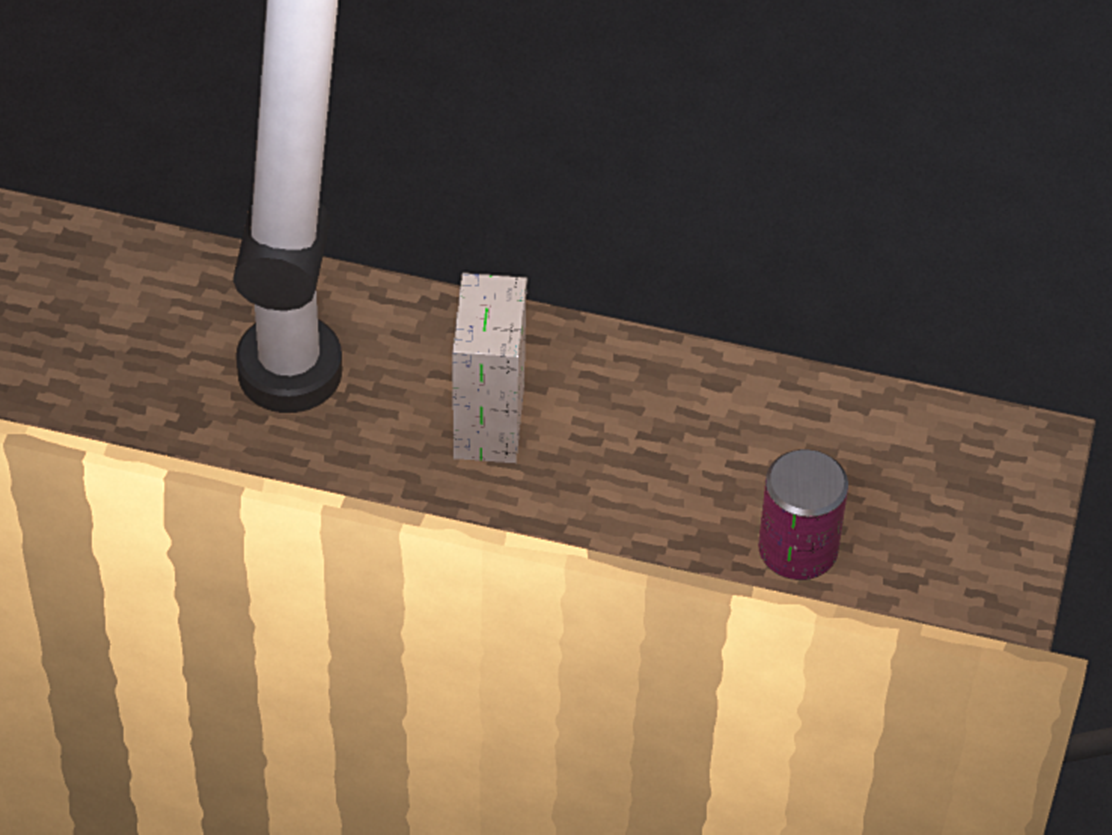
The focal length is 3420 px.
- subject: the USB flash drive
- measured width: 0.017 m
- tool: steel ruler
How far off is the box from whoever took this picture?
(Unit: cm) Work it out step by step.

True span ≈ 6.3 cm
Edge pixels: (454, 366), (524, 369)
Span in pixels = sqrt((524 - 454)^2 + (369 - 366)^2) = 70 px
Depth = focal length * true span / span in pixels = 3420 * 6.3 / 70 = 307.8 cm
